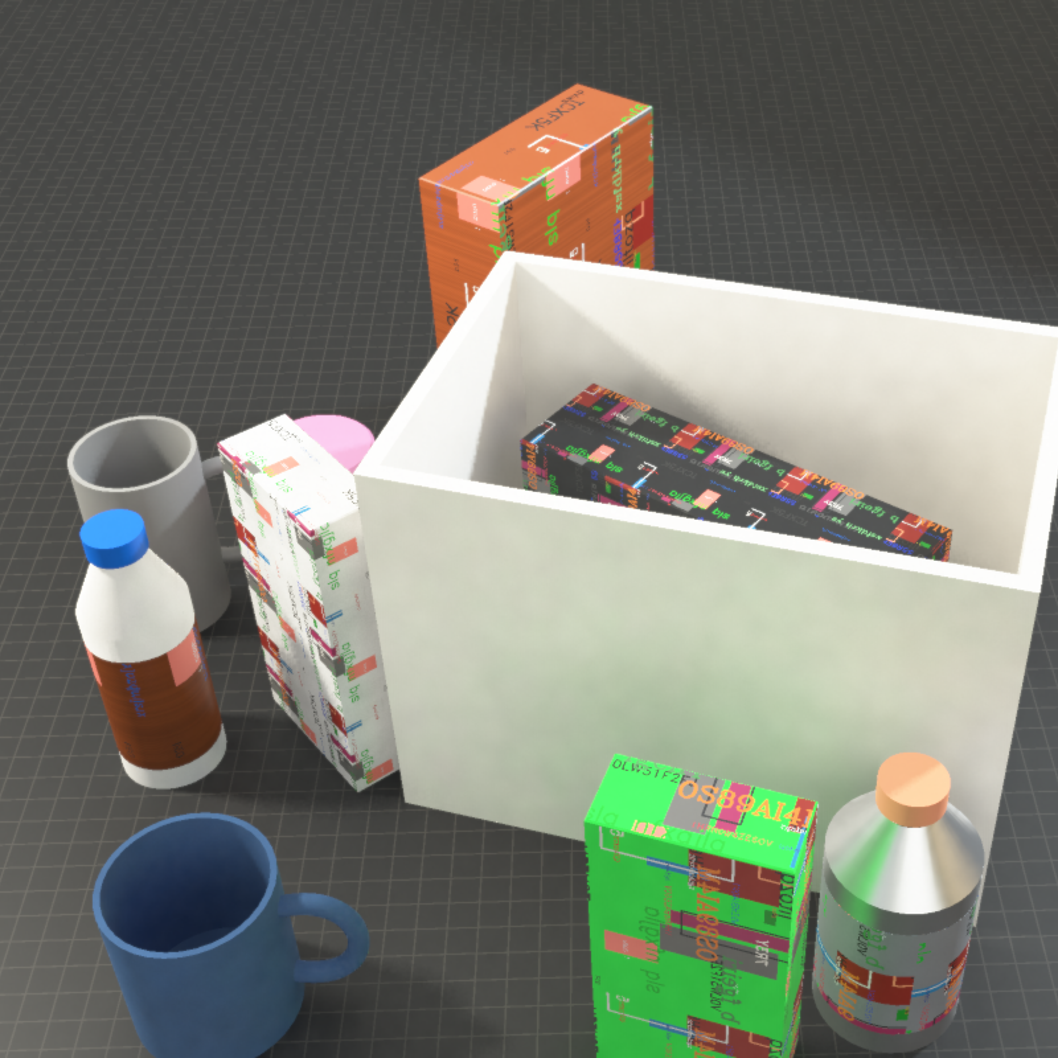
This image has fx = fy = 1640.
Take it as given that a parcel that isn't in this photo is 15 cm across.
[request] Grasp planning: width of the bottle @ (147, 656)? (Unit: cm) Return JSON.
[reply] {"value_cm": 5.4}
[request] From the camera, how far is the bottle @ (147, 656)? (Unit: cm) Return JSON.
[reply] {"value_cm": 81.8}
